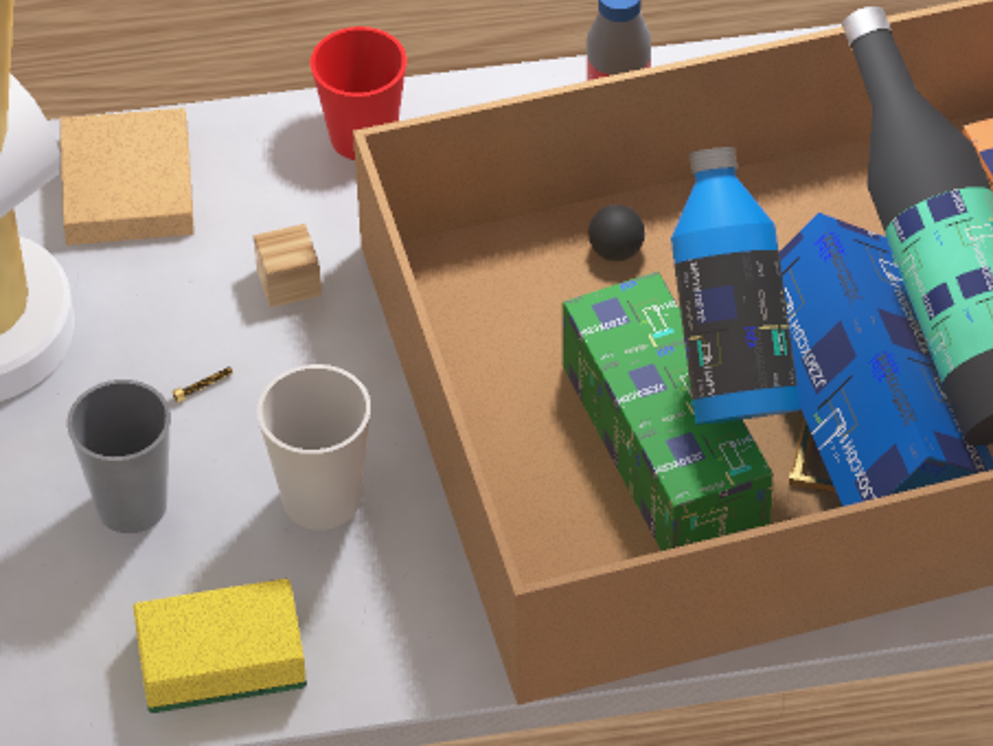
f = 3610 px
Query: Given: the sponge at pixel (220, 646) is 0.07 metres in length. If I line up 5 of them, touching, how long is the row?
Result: 0.35 metres
